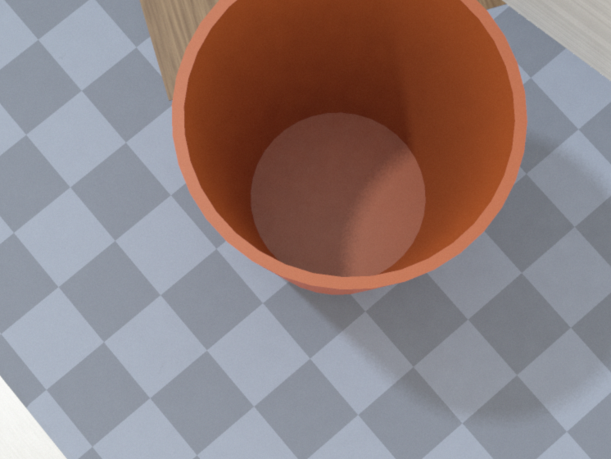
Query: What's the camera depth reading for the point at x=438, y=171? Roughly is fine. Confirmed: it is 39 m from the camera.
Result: Roughly 39 centimetres. The 39 m figure must have the wrong number or unit.
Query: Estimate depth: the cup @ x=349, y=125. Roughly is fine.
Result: 42 centimetres
